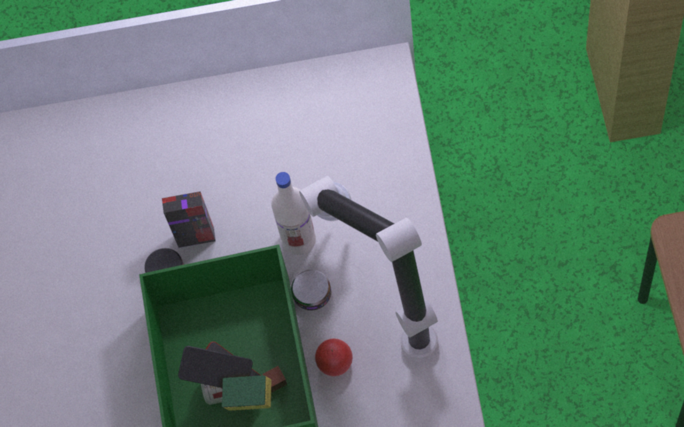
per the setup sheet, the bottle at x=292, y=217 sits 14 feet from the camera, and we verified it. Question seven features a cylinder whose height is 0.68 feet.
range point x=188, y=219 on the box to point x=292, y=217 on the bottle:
1 foot
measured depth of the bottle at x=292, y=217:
14 feet
